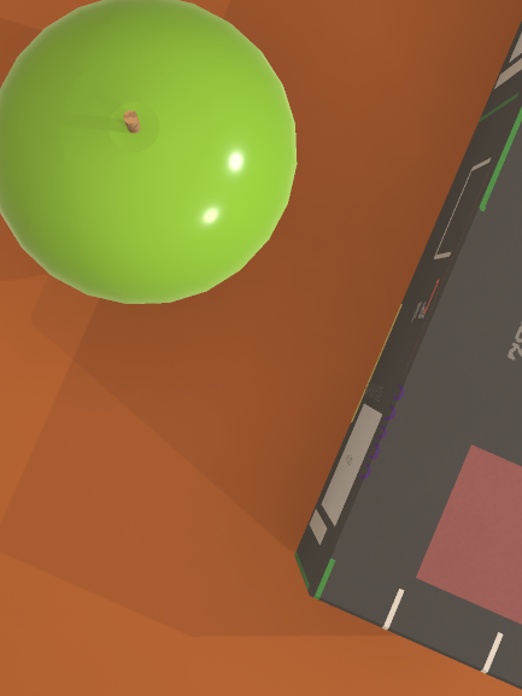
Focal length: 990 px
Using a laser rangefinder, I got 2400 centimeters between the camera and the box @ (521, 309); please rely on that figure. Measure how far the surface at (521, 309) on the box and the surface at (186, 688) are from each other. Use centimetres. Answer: Approximately 12.4 centimeters.
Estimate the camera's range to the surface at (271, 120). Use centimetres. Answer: It's roughly 19.8 centimeters from the lens.
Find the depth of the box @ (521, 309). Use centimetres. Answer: It looks closer to 21.8 centimeters, so I'd double-check that 2400 centimeters.
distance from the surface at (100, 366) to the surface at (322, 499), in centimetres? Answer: Roughly 6.4 centimeters.
